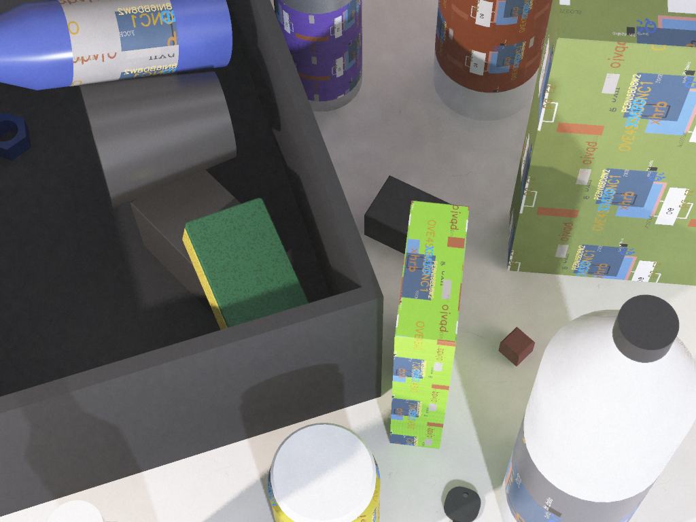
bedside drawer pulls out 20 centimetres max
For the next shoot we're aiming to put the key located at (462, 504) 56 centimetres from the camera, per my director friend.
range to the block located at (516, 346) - 92.9 centimetres
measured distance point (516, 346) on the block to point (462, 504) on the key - 12.4 centimetres
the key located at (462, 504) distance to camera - 88.9 centimetres
